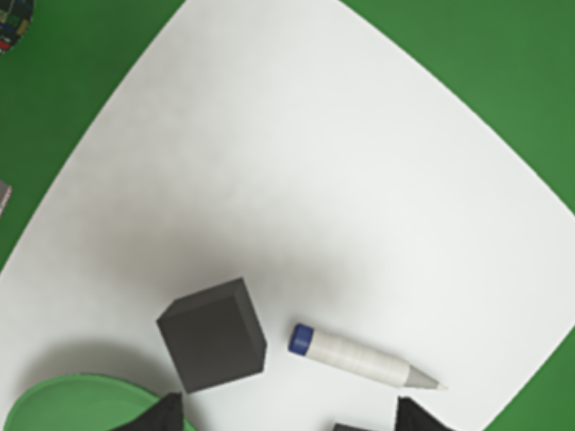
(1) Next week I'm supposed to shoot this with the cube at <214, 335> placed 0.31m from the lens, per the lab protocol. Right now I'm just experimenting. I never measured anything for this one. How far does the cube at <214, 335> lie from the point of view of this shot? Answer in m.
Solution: 0.212
